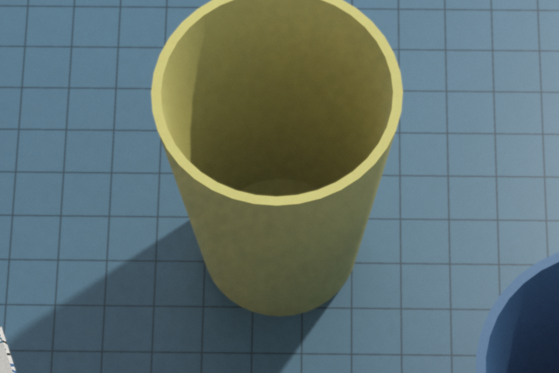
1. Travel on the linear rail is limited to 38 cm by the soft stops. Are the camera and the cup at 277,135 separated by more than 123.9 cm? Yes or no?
no
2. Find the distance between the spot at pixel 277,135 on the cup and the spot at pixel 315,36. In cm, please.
6.2 cm
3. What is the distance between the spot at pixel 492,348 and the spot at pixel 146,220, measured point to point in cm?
15.6 cm
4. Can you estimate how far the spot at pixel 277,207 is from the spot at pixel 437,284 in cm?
12.6 cm
